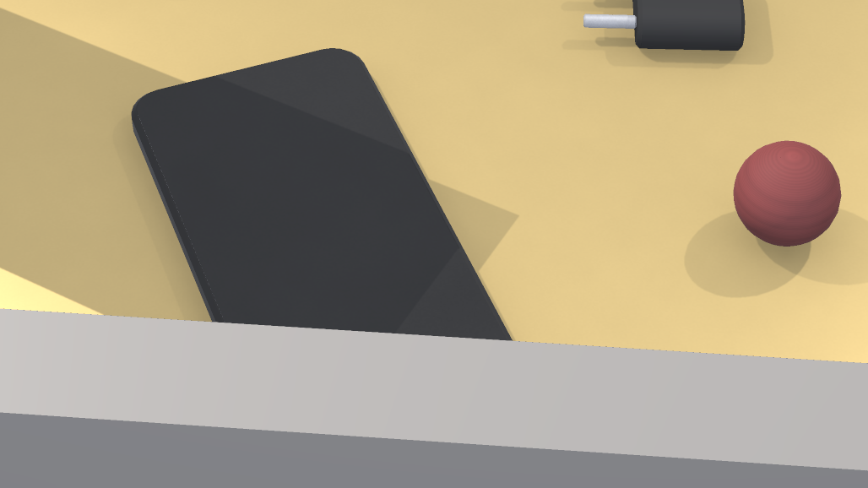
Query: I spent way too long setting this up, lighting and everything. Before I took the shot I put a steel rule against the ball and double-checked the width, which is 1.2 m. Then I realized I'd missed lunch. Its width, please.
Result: Roughly 1.2 inches. The 1.2 m figure must have the wrong number or unit.
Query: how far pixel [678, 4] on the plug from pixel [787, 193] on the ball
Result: Roughly 3.9 inches.
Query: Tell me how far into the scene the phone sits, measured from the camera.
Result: That's 26.6 inches.
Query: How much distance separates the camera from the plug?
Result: Roughly 28.5 inches from the viewpoint.
